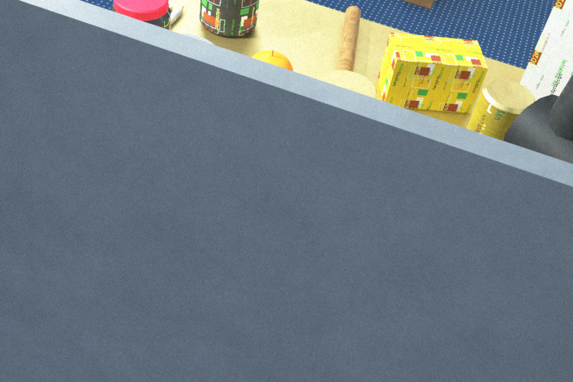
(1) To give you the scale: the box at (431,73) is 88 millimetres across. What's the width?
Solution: 88 millimetres.
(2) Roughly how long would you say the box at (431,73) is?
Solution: 125 millimetres.
